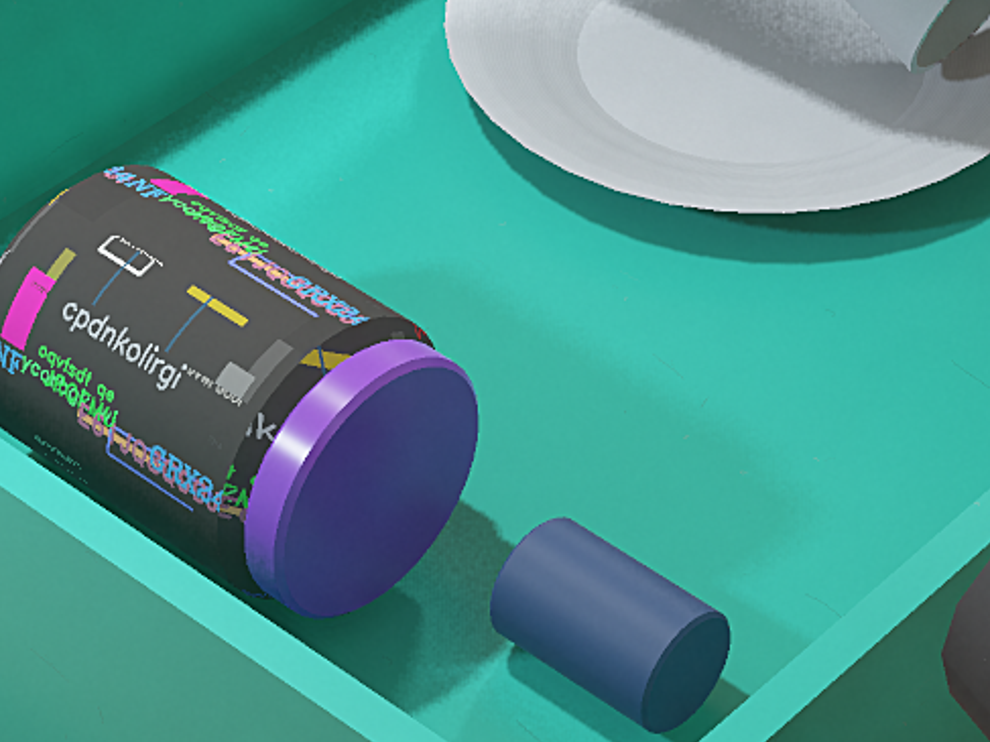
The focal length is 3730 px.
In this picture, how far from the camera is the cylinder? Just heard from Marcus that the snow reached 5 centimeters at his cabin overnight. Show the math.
Physical span ≈ 6.6 cm
Edge pixels: (506, 560), (711, 688)
Apparent span = √((711 − 506)² + (688 − 560)²) = 242 px
Distance from the camera = focal length × physical span / apparent span = 3730 × 6.6 / 242 = 101.7 cm
